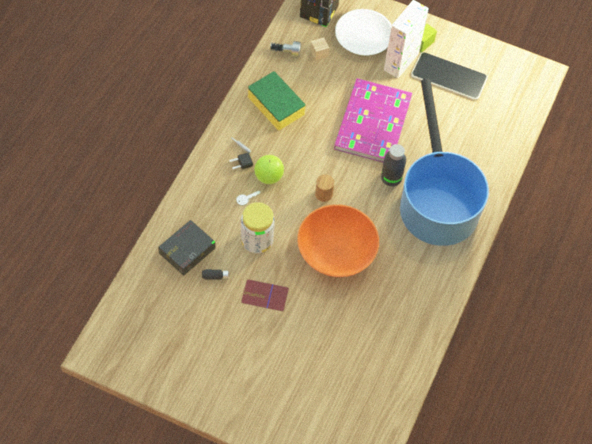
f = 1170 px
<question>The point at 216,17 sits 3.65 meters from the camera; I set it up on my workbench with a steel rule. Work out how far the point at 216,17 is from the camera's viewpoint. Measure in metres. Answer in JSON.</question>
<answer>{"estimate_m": 3.65}</answer>
